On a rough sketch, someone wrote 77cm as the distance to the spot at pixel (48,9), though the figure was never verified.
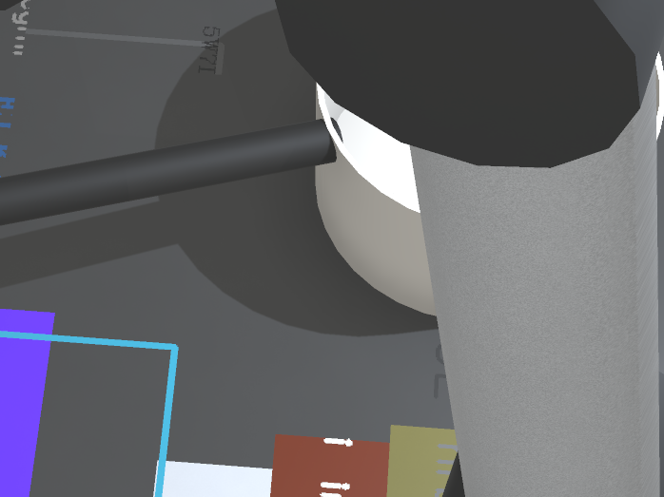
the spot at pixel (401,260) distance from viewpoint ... 114.5cm.
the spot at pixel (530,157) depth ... 62.6cm.
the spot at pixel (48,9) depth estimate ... 126.7cm.
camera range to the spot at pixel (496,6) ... 57.6cm.
